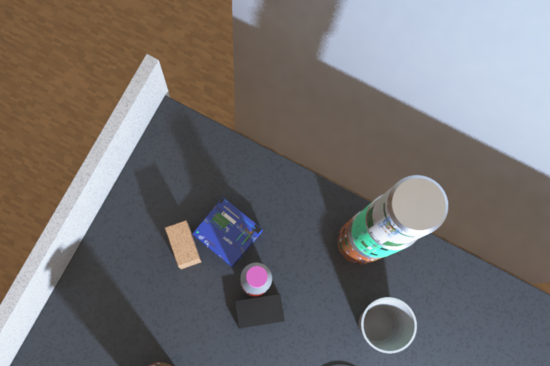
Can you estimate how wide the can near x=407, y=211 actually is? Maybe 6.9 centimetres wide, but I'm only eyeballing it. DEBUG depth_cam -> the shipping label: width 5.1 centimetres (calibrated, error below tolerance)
approx. 6.2 centimetres

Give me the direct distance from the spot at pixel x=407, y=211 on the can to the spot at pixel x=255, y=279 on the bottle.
approx. 27.7 centimetres

